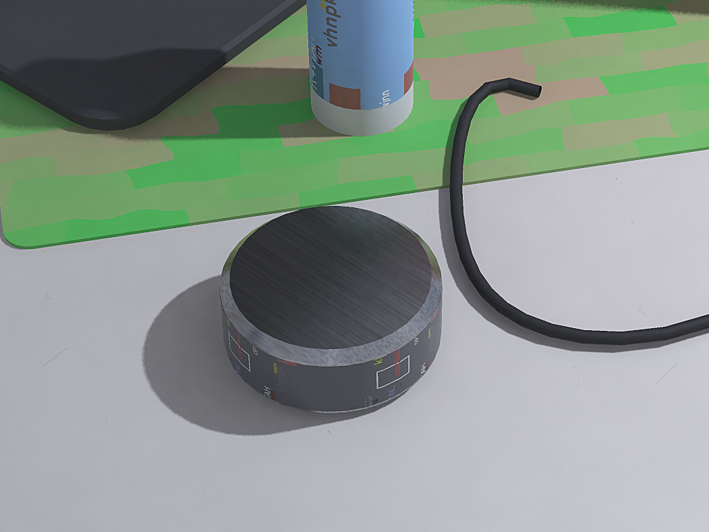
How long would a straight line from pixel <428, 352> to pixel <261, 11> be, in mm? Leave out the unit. 225
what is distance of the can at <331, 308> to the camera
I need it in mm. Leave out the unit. 767
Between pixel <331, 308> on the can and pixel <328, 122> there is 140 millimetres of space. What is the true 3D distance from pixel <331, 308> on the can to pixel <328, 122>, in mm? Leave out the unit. 140
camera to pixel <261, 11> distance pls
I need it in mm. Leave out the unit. 906
